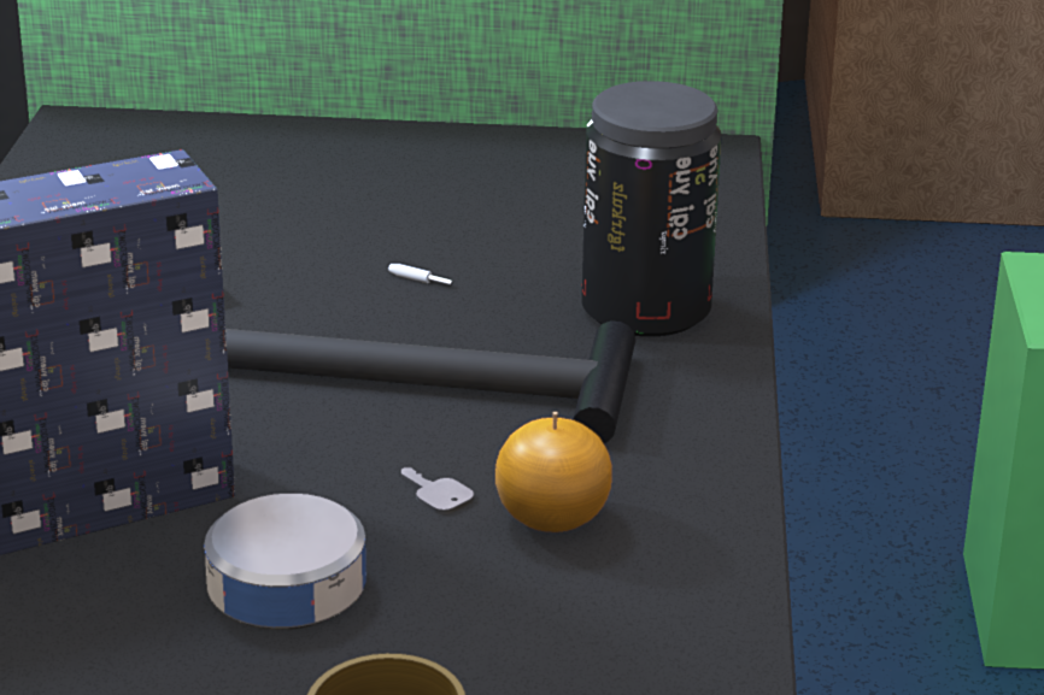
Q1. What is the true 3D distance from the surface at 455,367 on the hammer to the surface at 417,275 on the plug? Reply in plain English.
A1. Just about 0.15 m.

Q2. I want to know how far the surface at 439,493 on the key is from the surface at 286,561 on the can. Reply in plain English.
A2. Around 0.14 m, point to point.

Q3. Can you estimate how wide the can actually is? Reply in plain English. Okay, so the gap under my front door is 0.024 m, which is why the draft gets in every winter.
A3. 0.08 m wide.

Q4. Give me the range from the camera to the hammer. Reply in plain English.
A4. The hammer sits about 1.35 m away.

